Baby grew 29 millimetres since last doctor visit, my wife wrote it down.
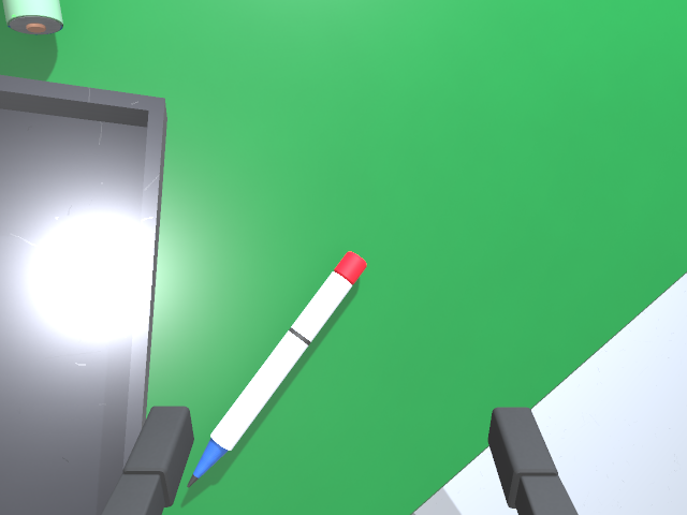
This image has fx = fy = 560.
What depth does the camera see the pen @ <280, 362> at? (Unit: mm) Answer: 227 millimetres.
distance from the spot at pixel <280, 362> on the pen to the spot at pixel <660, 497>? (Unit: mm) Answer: 1272 millimetres.
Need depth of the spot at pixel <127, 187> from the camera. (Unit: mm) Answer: 217 millimetres.
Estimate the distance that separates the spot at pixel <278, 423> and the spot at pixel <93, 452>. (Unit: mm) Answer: 73 millimetres.
